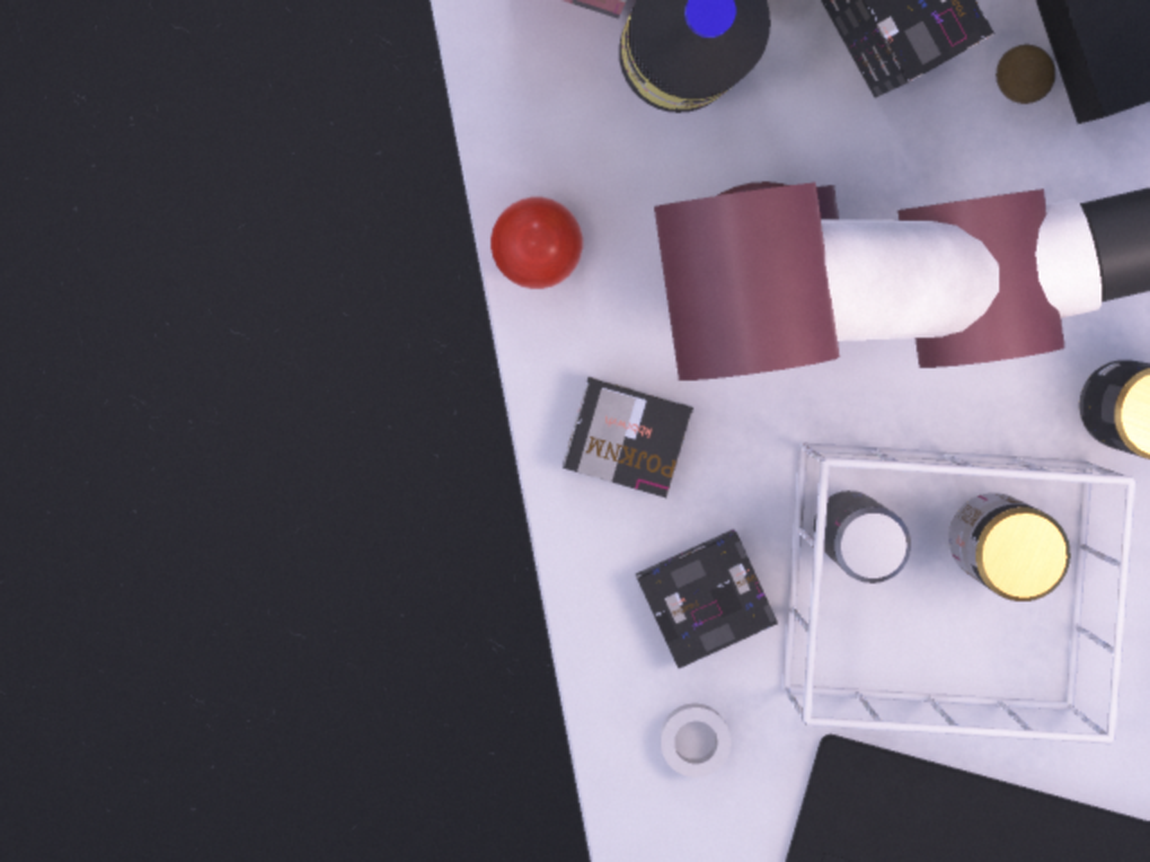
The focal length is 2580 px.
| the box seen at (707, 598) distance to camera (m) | 1.88 |
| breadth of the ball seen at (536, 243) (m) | 0.06 |
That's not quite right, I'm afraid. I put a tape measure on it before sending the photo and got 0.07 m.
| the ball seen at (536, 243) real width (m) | 0.07 |
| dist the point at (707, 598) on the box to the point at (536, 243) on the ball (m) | 0.32 |
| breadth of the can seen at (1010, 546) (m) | 0.07 |
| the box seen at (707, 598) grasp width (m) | 0.09 |
